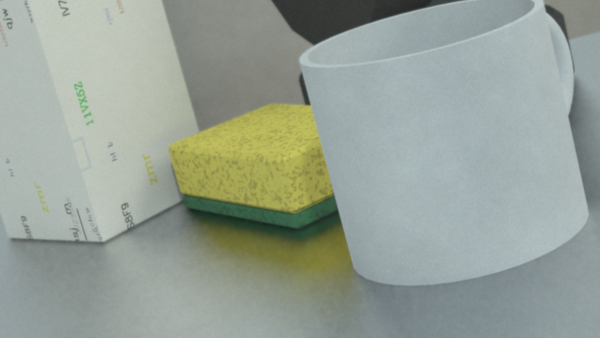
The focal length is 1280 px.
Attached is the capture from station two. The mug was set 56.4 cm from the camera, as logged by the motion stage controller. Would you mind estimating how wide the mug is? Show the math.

Depth = 56.4 cm (as stated)
Edge pixels: (329, 174), (569, 111)
Apparent span = sqrt((569 - 329)**2 + (174 - 111)**2) = 248 px
Physical span = depth * apparent span / focal length = 56.4 * 248 / 1280 = 10.9 cm
